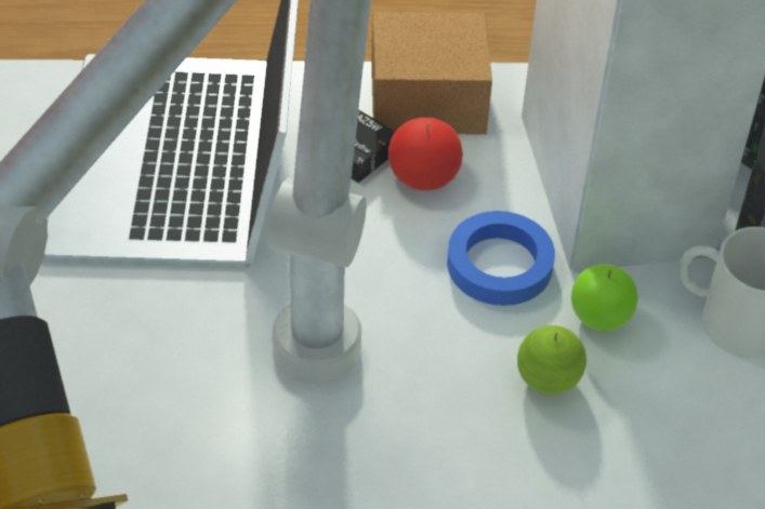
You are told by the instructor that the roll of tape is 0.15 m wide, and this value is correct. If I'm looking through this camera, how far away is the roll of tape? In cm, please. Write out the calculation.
Actual size ≈ 15.0 cm, as given
Edge pixels: (448, 249), (552, 266)
Size in pixels = √((552 − 448)² + (266 − 249)²) = 105 px
Focal length ≈ 1560 px
Depth = focal length × actual size ÷ size in pixels = 1560 × 15.0 ÷ 105 = 222.9 cm
